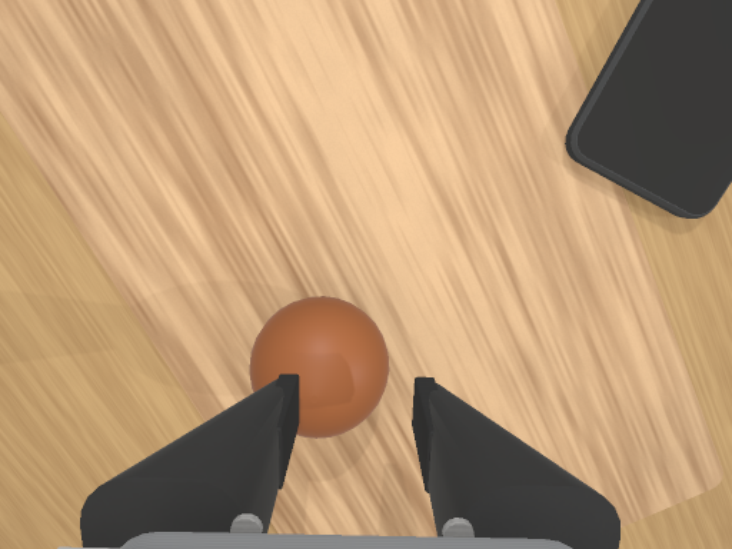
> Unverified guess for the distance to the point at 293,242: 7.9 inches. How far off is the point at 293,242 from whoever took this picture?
7.6 inches
